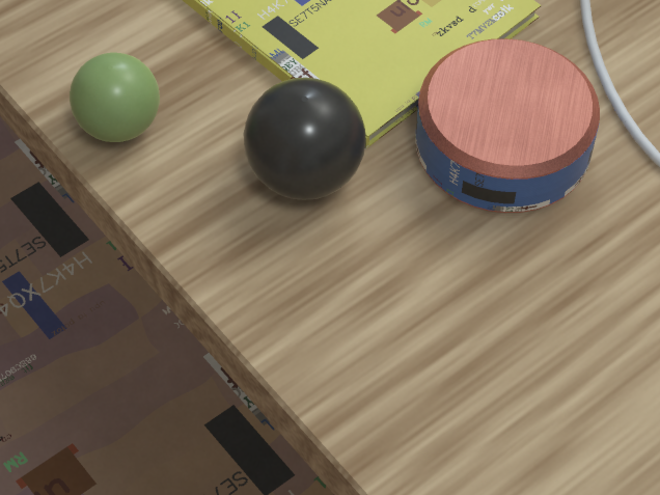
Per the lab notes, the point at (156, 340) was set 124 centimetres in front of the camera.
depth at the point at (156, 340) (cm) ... 124
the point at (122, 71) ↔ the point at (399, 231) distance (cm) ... 12
